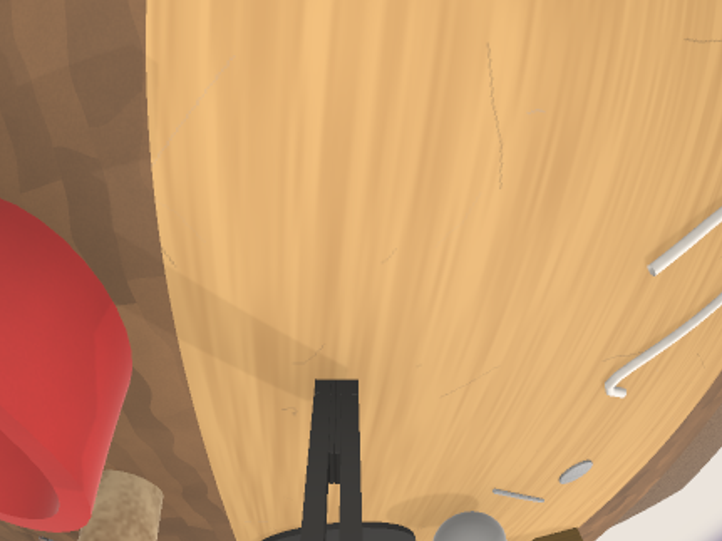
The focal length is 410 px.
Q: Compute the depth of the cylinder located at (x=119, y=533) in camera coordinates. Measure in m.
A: 0.118 metres
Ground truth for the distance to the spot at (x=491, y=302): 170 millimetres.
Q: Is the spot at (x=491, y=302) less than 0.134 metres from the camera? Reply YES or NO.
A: NO
